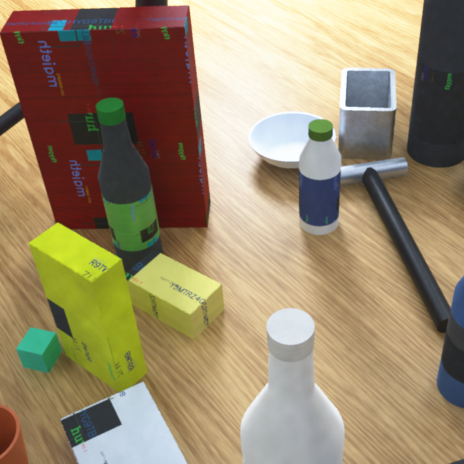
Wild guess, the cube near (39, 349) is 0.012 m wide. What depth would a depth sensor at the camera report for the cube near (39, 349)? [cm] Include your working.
Physical size ≈ 4.7 cm
Edge pixels: (18, 345), (59, 354)
Apparent size = sqrt((59 - 18)^2 + (354 - 345)^2) = 42 px
Focal length ≈ 730 px
Depth = focal length * physical size / apparent size = 730 * 4.7 / 42 = 81.7 cm
